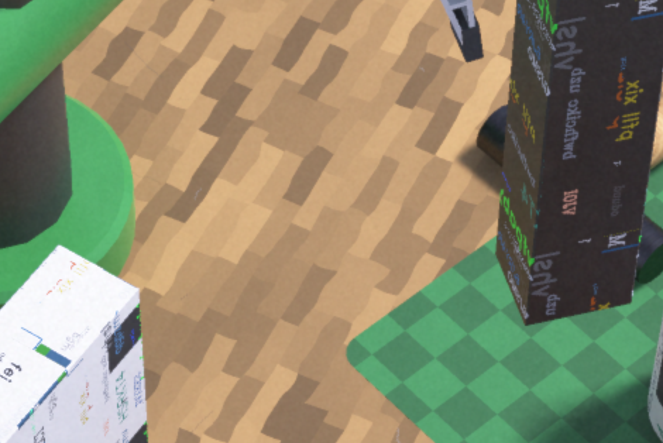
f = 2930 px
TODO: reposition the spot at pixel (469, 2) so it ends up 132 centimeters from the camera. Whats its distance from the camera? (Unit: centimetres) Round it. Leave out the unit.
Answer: 99
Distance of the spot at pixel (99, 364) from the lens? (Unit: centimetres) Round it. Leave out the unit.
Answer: 117
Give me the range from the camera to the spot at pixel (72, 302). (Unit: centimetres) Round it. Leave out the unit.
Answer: 116
